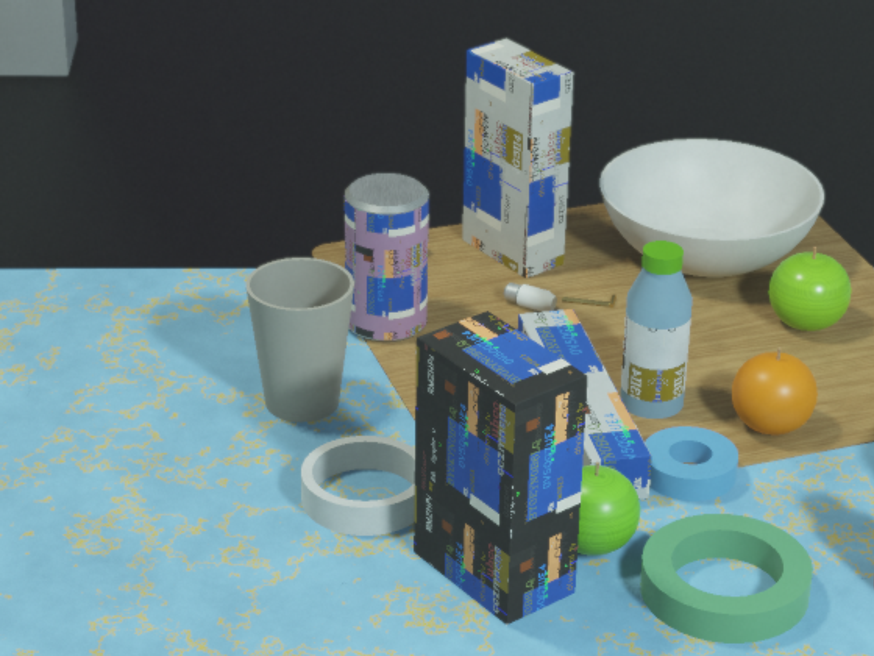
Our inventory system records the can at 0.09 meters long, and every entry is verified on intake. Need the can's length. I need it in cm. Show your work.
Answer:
True size ≈ 9.0 cm (given)
There's nothing to calculate: the length is 9.0 cm.
